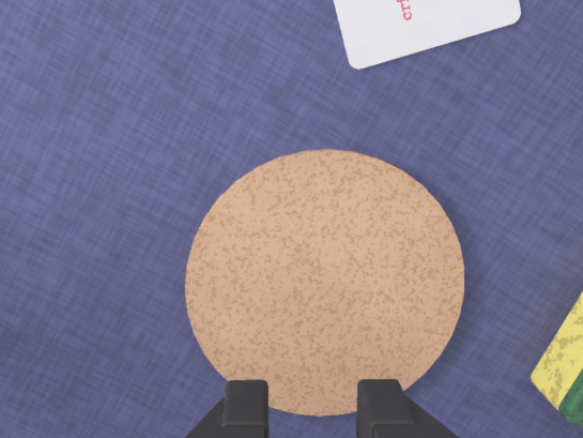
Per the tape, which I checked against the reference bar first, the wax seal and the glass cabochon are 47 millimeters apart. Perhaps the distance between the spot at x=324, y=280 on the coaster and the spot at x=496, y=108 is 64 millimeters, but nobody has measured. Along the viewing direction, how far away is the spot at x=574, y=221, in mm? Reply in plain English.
About 212 millimeters from the camera.
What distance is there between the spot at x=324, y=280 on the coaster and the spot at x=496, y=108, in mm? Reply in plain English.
It's about 77 millimeters.
